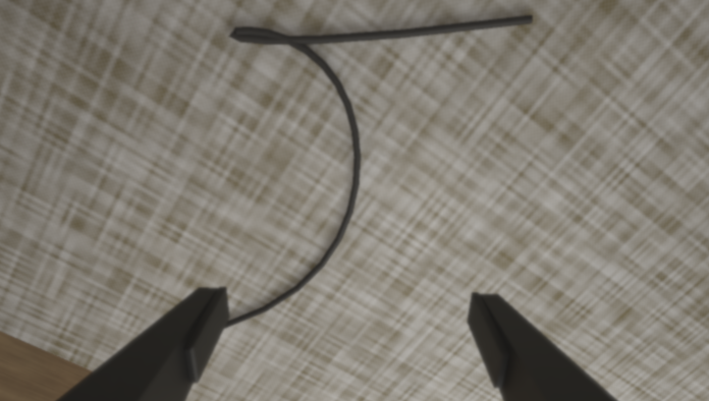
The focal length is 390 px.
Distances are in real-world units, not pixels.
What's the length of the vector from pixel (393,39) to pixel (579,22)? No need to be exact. 8cm
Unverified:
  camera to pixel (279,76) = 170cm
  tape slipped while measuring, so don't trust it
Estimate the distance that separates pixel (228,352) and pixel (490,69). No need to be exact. 20cm
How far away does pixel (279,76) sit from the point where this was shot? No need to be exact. 17cm
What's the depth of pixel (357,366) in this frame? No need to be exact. 22cm
